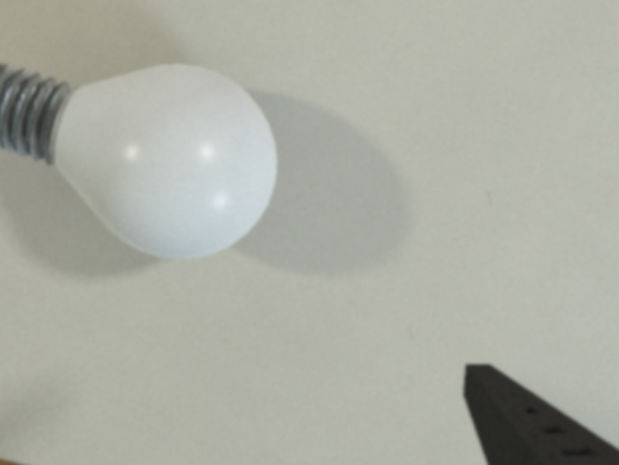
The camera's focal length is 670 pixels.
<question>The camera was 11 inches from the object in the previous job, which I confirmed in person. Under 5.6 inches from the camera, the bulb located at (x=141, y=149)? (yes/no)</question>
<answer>no</answer>
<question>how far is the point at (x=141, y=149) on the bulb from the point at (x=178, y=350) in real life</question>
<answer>I'd say 4.2 inches.</answer>
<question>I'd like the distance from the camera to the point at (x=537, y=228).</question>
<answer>The point at (x=537, y=228) sits about 9.7 inches away.</answer>
